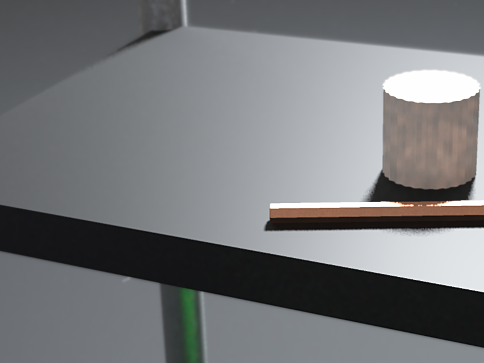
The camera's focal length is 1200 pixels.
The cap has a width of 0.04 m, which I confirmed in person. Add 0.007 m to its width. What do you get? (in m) 0.047 m
